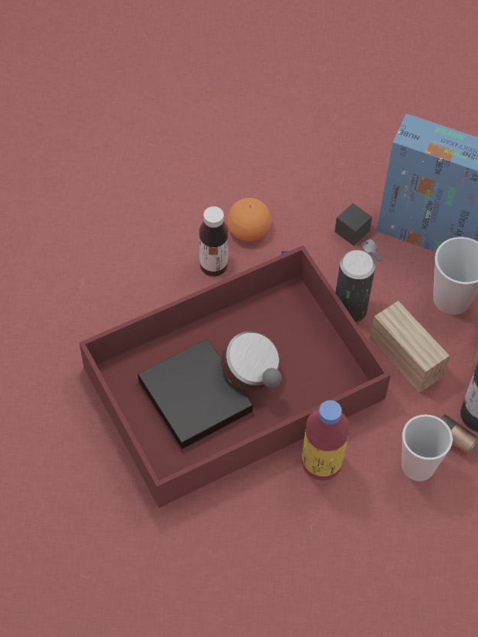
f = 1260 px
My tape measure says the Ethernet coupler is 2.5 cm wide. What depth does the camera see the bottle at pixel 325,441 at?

173 cm

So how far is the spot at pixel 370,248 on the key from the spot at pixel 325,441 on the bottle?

43 cm

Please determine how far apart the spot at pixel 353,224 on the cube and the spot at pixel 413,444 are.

39 cm

